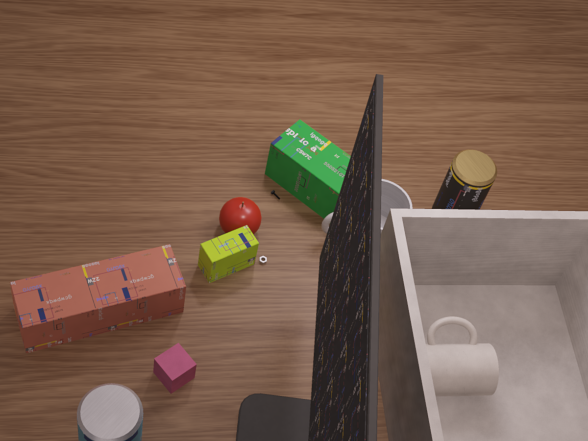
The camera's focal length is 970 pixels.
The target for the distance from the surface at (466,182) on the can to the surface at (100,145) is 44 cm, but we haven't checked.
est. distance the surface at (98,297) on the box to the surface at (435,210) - 45 cm
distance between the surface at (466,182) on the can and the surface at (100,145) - 54 cm
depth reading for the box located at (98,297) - 124 cm
